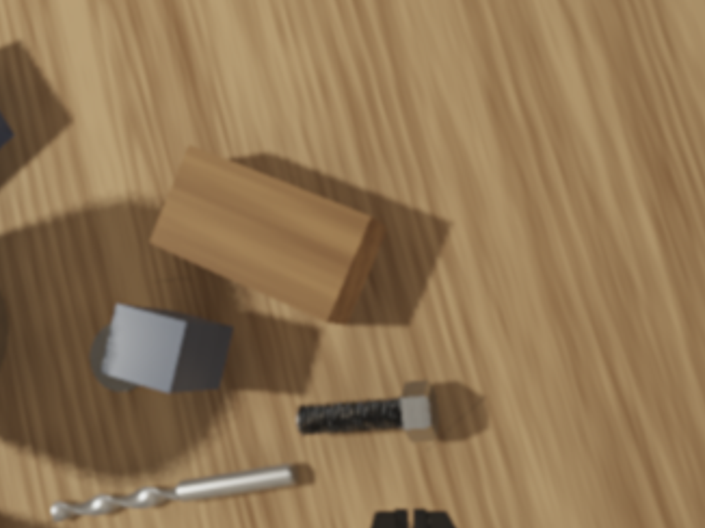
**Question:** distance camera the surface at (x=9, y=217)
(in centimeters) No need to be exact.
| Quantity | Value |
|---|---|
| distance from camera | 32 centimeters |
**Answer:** 32 centimeters

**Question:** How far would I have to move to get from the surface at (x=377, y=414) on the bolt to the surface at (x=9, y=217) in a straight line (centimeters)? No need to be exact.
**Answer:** approx. 18 centimeters

